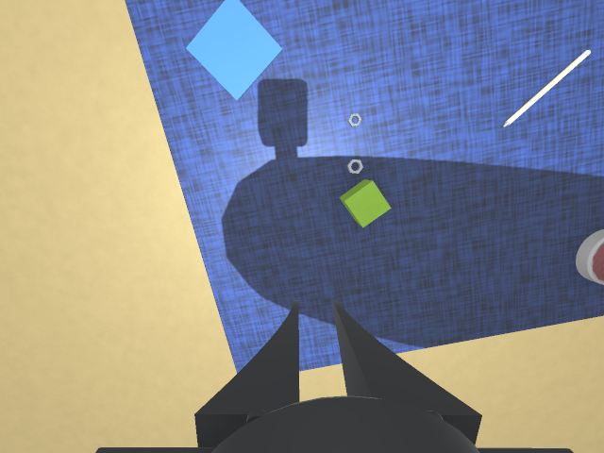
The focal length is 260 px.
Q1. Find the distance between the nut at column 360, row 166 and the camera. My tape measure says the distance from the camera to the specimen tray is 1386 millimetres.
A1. Estimated at 371 millimetres.

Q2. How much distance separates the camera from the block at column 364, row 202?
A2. About 345 millimetres from the camera.

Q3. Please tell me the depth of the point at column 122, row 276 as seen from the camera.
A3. Estimated at 1154 millimetres.

